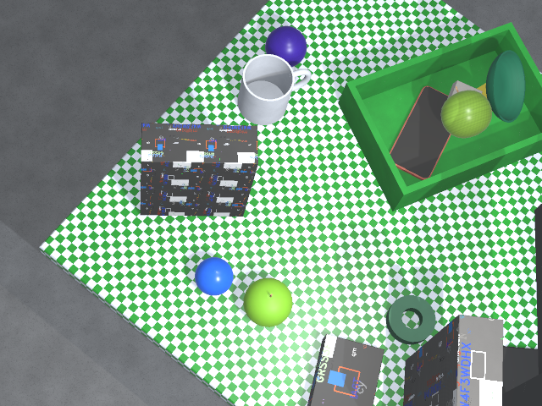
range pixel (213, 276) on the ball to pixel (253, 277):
9 centimetres.
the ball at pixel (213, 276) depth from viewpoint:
156 centimetres.
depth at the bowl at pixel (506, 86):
172 centimetres.
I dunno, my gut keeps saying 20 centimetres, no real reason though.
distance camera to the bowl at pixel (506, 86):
172 centimetres.
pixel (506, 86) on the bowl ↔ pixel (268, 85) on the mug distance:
38 centimetres.
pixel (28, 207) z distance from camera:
230 centimetres.
